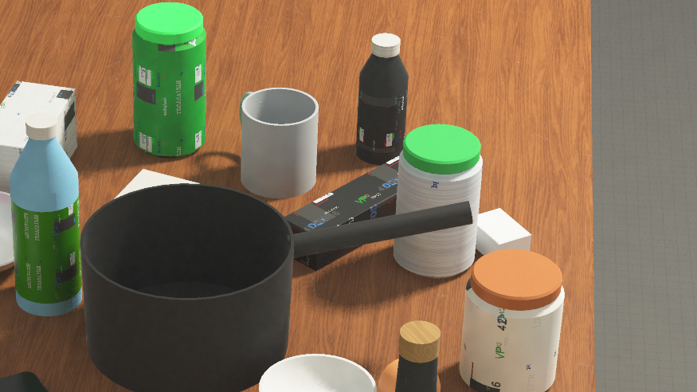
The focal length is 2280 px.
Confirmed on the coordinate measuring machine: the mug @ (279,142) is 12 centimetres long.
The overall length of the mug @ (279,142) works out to 12 centimetres.
